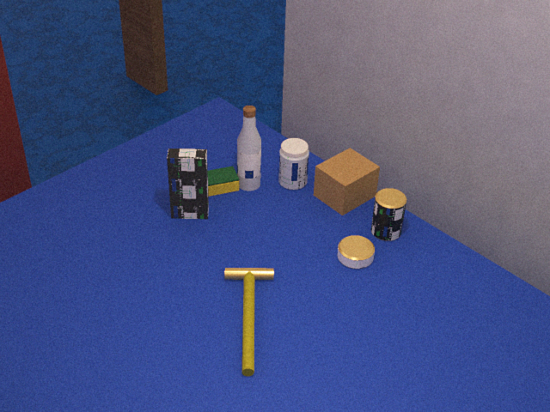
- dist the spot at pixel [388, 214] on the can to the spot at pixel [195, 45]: 8.8 ft
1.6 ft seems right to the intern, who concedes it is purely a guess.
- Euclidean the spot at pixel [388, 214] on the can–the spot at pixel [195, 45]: 8.8 ft
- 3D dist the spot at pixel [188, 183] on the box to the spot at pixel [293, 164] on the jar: 0.9 ft
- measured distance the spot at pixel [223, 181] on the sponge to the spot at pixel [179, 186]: 0.5 ft
